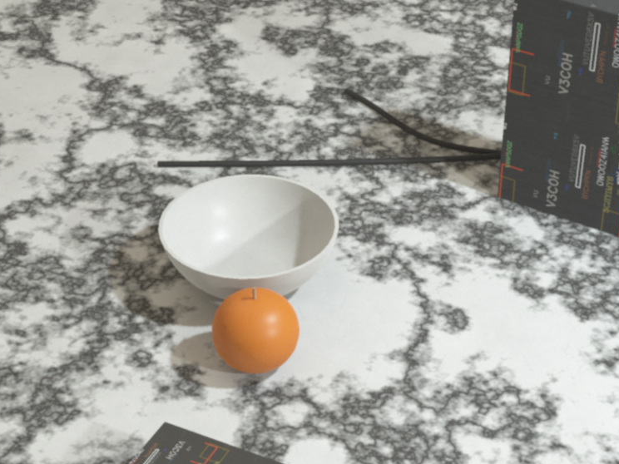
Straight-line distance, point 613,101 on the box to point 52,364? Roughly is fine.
about 49 cm
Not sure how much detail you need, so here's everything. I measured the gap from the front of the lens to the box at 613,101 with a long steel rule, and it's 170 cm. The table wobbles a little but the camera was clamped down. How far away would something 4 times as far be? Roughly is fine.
680 cm
